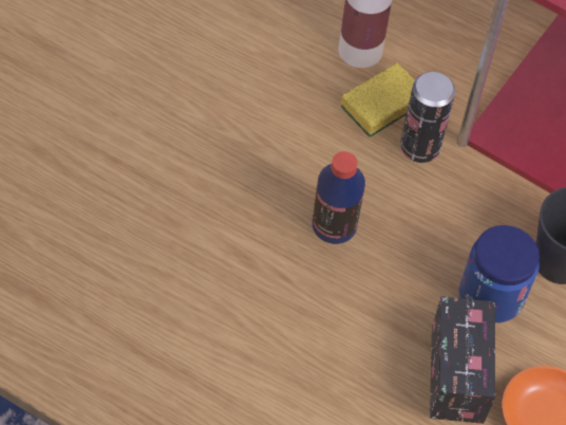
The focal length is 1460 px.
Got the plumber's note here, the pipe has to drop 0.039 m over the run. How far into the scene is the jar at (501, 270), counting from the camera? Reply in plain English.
The camera sees the jar at (501, 270) at a depth of 1.69 m.
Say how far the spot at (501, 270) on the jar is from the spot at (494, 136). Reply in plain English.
Measured point to point, the spot at (501, 270) on the jar and the spot at (494, 136) are 0.27 m apart.
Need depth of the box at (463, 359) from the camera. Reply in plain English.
The range from the camera to the box at (463, 359) is 1.66 m.
